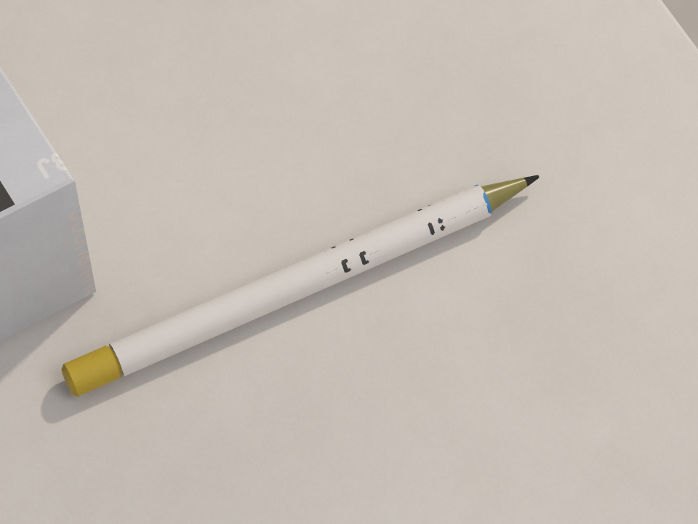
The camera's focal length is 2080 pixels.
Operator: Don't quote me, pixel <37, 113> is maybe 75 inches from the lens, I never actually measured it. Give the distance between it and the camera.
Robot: Looks like 21.6 inches.
